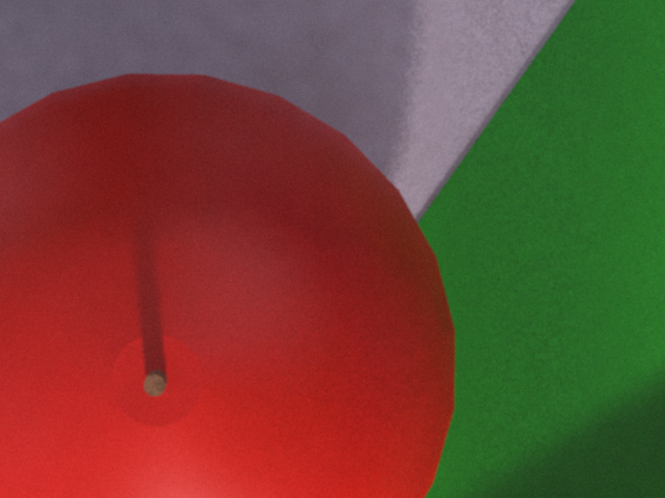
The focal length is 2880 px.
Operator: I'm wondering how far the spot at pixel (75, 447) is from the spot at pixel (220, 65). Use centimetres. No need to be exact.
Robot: Close to 9 centimeters.
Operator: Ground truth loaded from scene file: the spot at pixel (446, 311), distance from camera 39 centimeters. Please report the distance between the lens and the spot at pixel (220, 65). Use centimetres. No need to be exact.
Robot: 43 centimeters from the camera.
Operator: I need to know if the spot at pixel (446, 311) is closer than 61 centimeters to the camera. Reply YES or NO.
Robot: YES.
